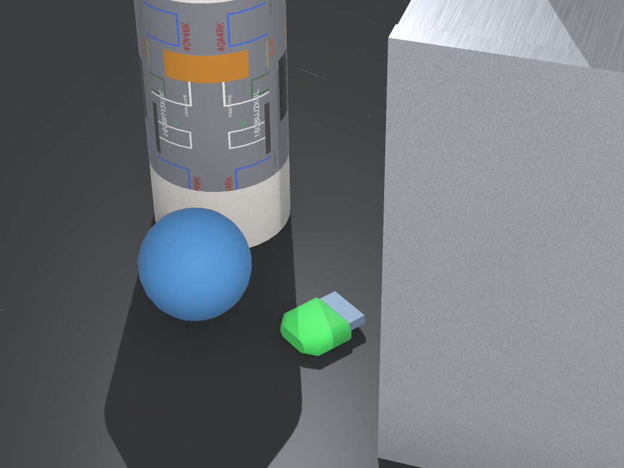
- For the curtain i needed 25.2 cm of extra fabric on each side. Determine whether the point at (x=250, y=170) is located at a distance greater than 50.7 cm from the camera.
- Yes
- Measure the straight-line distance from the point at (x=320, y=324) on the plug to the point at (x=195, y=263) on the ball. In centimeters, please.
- Approx. 7 cm
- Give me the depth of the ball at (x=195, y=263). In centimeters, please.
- Approx. 68.7 cm
